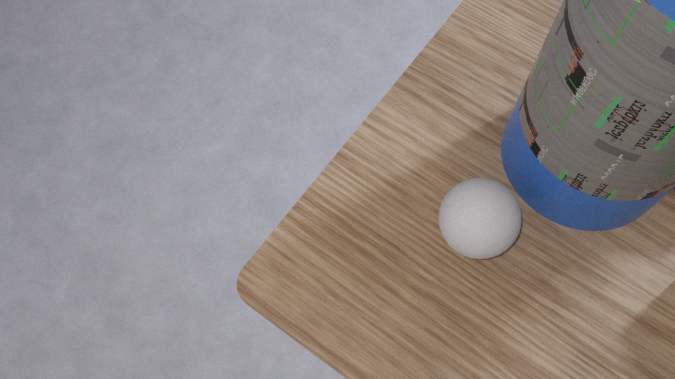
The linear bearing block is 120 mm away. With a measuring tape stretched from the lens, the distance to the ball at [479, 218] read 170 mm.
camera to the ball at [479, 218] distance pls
170 mm
